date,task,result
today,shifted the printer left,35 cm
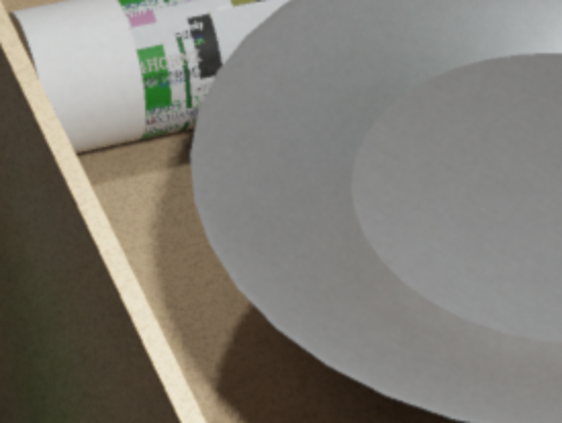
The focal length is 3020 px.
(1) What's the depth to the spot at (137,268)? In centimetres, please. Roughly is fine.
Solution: 116
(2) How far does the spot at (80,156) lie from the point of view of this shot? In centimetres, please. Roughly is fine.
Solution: 121
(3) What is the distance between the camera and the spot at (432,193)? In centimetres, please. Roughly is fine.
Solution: 105
